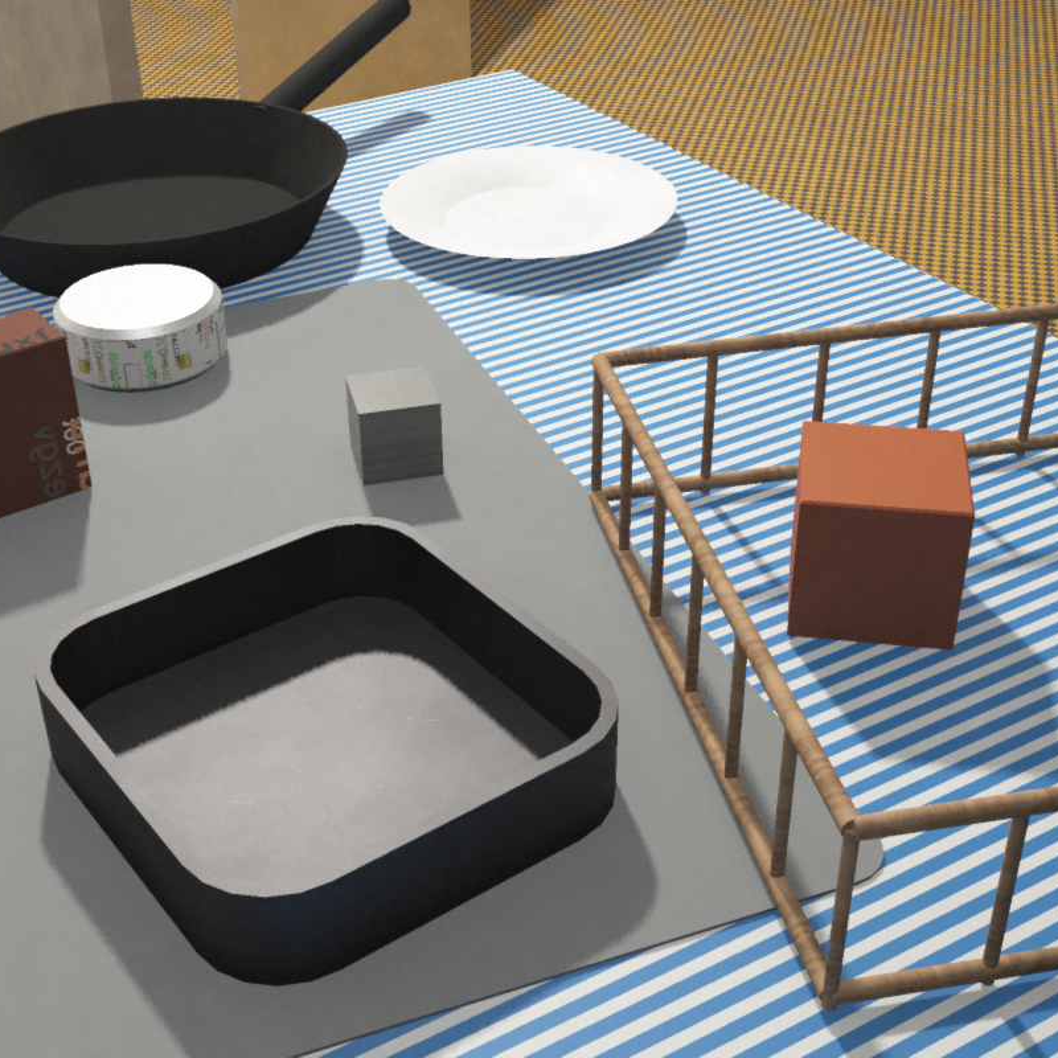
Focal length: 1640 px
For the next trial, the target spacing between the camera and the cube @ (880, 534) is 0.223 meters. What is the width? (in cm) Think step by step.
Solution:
Depth: about 60.2 cm
Endpoints: (792, 526), (970, 541)
Span in pixels = sqrt((970 - 792)^2 + (541 - 526)^2) = 179 px
Actual span = depth * span in pixels / focal length = 60.2 * 179 / 1640 = 6.6 cm
